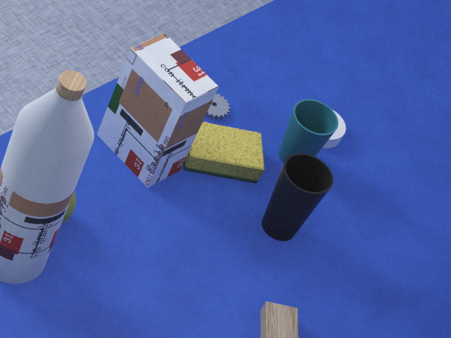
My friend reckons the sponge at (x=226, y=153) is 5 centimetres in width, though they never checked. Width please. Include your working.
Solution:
Distance ≈ 199.7 cm
Opposite edges: (191, 145), (263, 159)
Size in pixels = √((263 − 191)² + (159 − 145)²) = 73 px
Focal length ≈ 1500 px
Actual size = distance × size in pixels ÷ focal length = 199.7 × 73 ÷ 1500 = 9.7 cm
